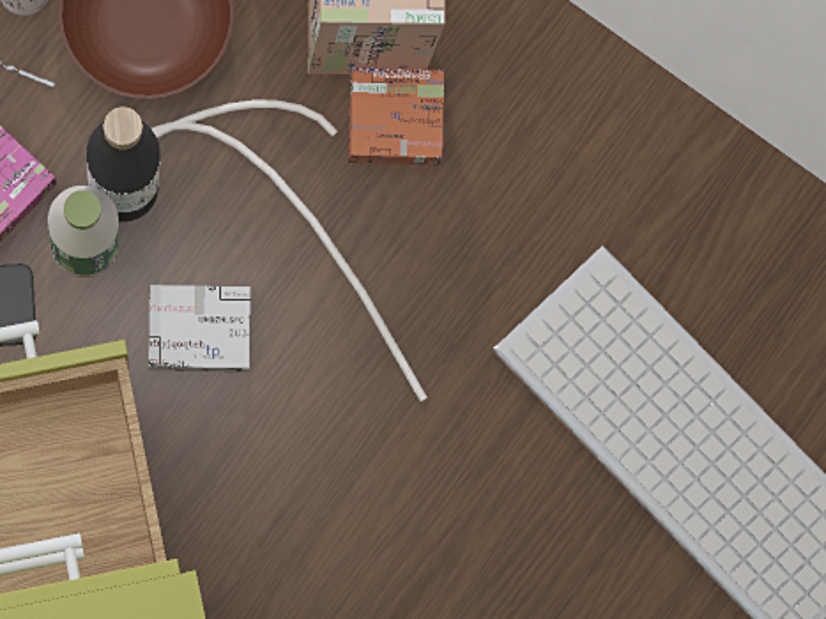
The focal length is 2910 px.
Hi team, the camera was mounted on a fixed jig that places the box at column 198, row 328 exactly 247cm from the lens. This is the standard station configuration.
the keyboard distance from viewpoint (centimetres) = 247
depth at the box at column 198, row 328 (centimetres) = 247
